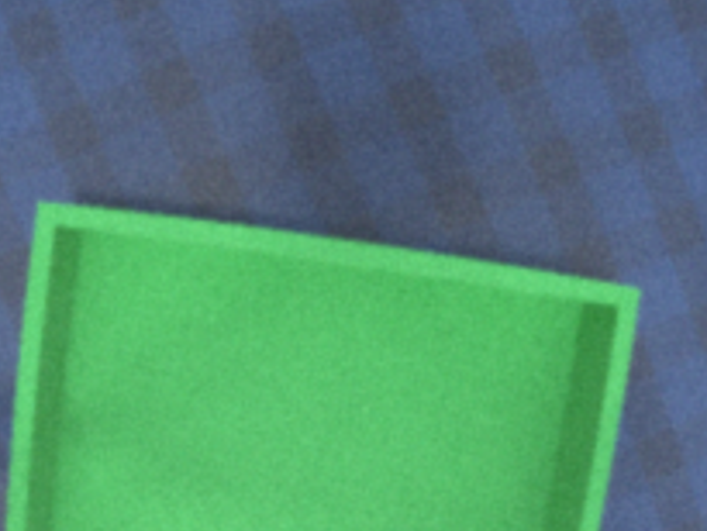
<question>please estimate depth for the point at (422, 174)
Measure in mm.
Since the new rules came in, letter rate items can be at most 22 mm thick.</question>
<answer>About 214 mm.</answer>
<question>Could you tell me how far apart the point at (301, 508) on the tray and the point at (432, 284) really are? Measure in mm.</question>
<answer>About 61 mm.</answer>
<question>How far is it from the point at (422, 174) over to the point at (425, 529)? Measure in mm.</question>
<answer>About 85 mm.</answer>
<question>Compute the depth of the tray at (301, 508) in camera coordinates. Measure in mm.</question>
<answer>About 208 mm.</answer>
